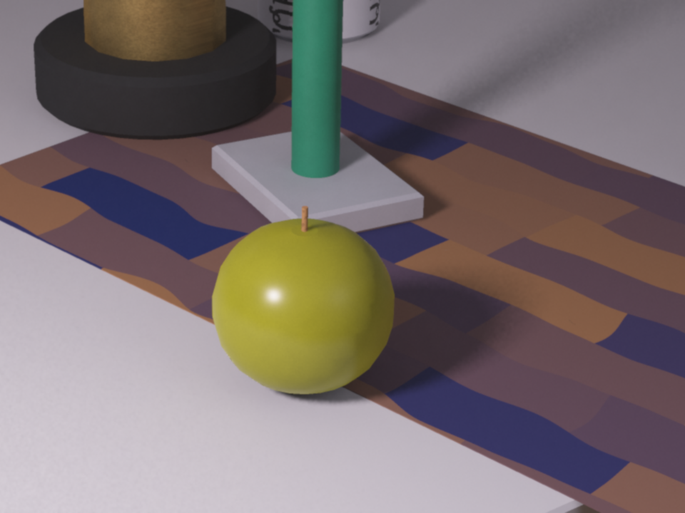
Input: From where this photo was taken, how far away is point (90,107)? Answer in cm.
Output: 98.5 centimetres.
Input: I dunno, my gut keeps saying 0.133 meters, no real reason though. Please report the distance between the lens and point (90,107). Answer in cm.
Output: 98.5 centimetres.
